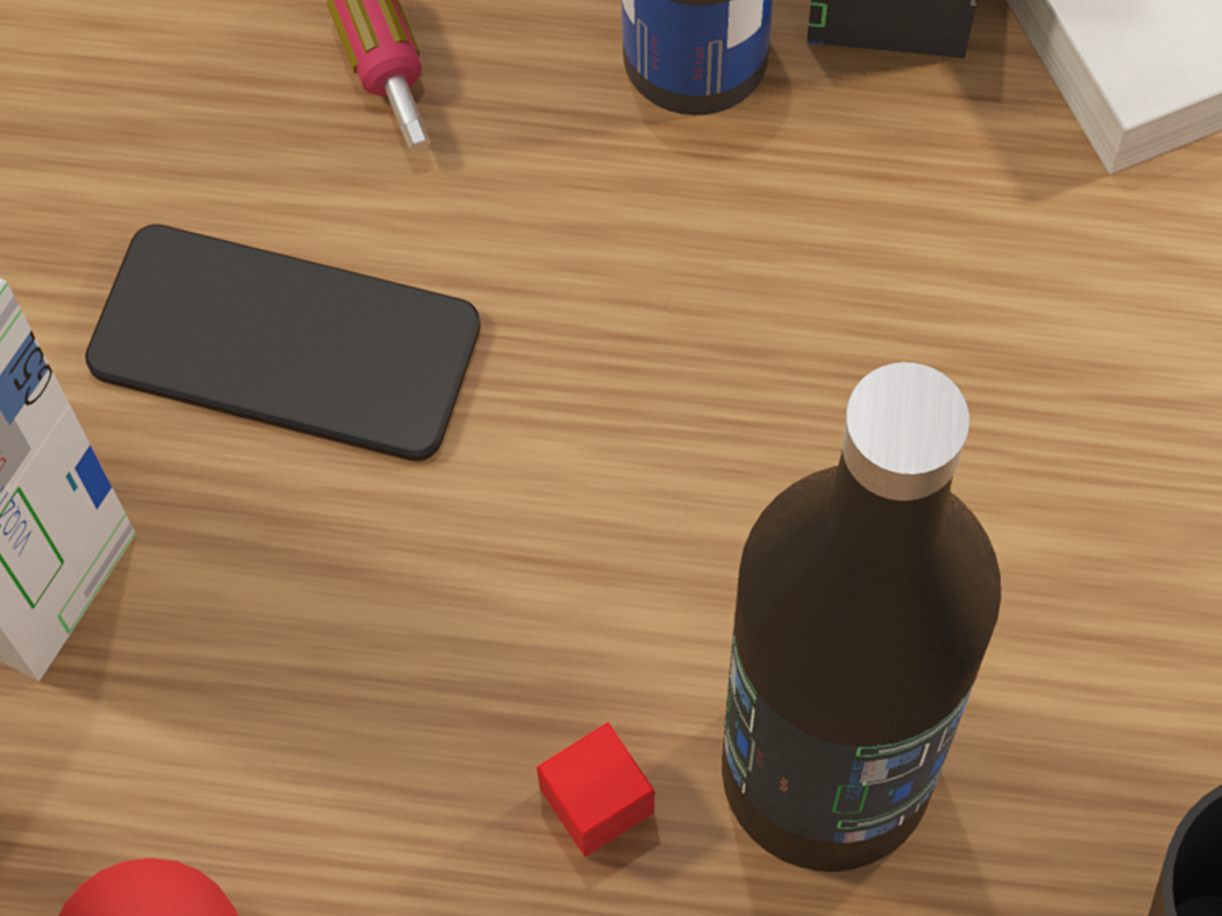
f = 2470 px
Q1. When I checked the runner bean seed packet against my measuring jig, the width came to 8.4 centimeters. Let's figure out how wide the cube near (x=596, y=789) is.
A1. 3.2 centimeters.

